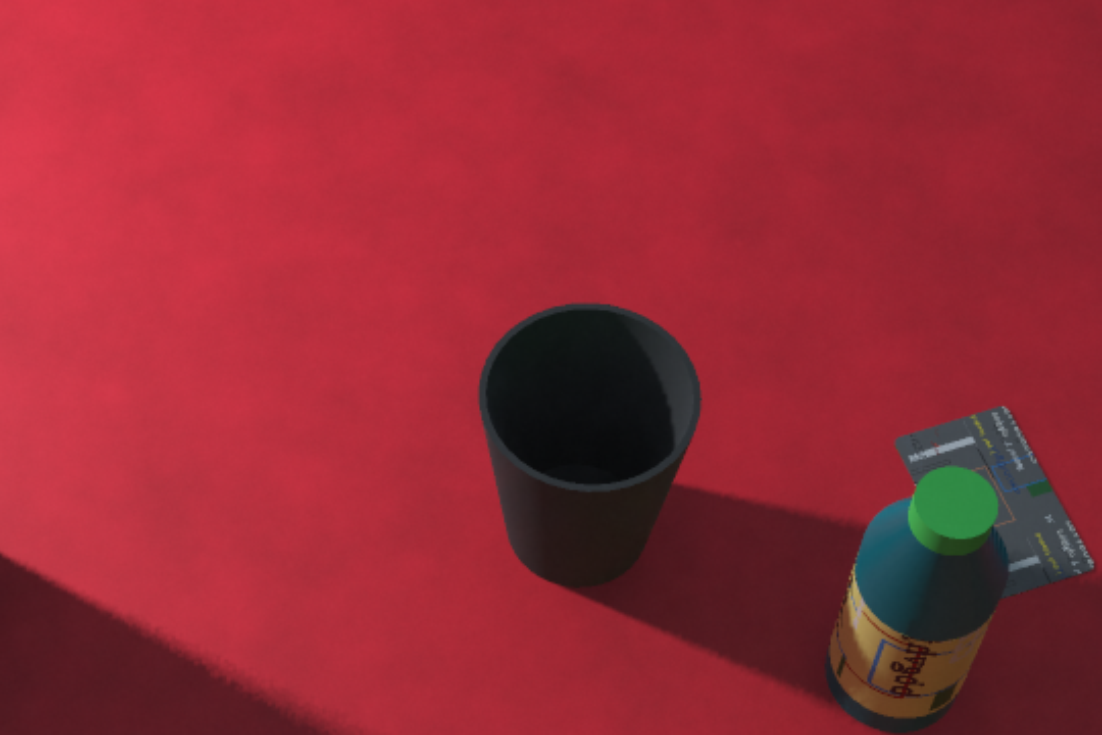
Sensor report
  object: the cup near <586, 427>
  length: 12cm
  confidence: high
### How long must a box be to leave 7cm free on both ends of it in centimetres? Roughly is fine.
26cm

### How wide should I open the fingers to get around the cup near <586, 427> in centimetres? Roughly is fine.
approx. 9cm

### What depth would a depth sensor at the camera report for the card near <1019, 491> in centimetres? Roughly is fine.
approx. 103cm

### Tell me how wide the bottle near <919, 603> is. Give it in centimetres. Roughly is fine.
approx. 5cm

